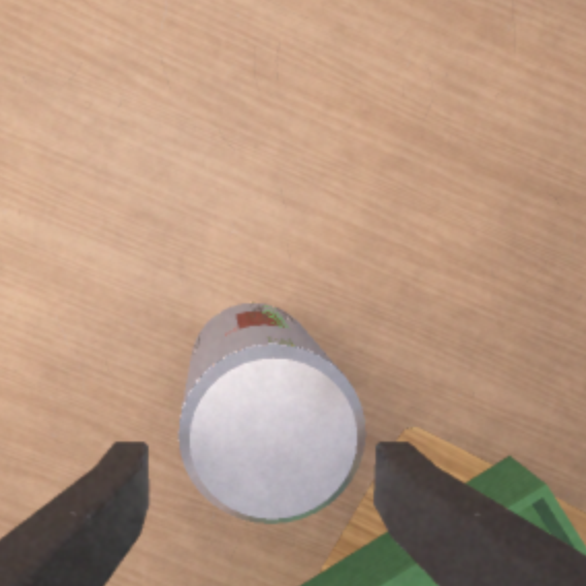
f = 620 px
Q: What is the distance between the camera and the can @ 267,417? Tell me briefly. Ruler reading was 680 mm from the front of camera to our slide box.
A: It's about 210 mm away.
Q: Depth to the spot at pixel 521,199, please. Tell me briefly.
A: Somewhere near 340 mm.
